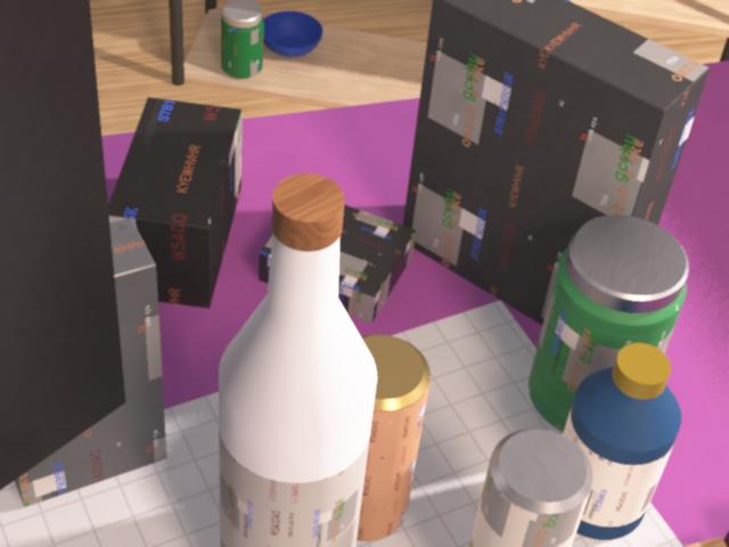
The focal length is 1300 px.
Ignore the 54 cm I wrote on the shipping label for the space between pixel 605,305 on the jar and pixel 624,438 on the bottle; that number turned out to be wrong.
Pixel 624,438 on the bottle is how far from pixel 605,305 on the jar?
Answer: about 7.9 cm
